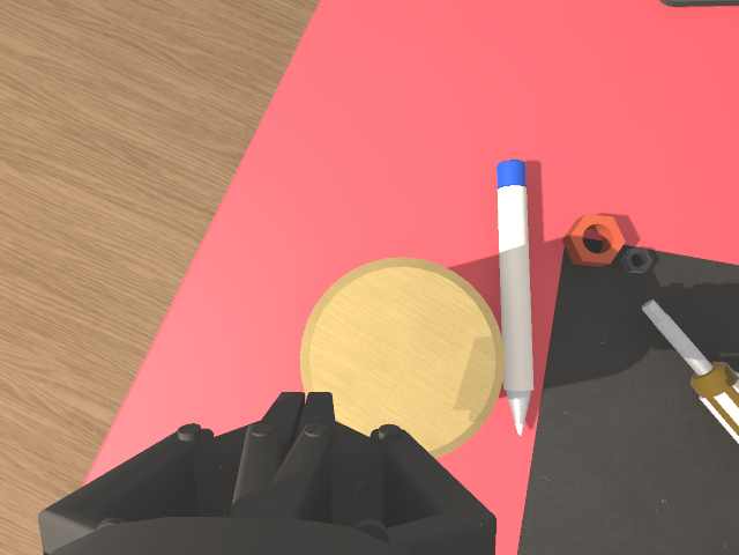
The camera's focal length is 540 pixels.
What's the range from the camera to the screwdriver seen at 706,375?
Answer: 278mm
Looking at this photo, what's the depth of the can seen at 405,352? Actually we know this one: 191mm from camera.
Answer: 191mm
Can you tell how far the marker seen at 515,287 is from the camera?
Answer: 287mm
